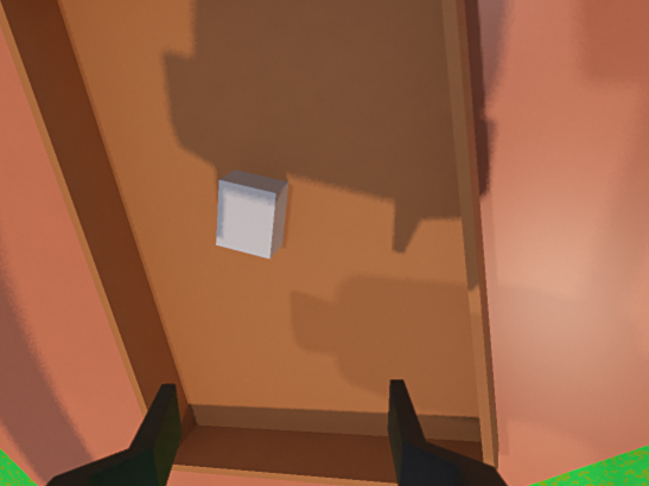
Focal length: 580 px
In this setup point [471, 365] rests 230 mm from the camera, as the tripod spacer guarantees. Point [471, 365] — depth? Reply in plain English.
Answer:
The depth is 230 mm.
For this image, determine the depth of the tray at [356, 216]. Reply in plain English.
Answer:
219 mm from the camera.
